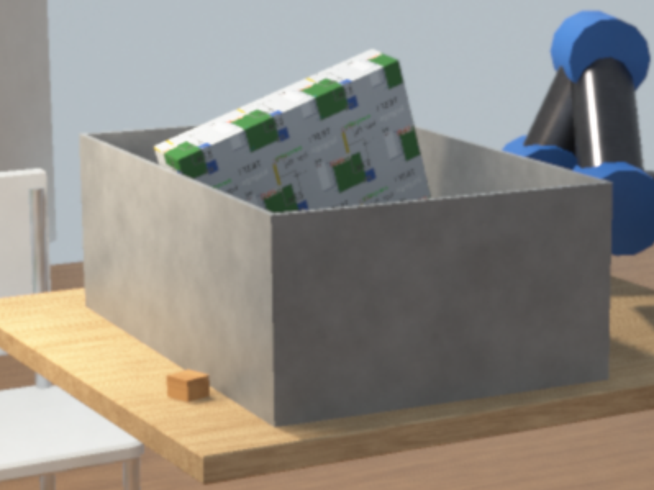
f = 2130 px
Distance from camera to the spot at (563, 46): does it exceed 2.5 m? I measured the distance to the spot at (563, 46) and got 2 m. no
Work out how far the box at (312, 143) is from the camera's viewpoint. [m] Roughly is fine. 1.8 m
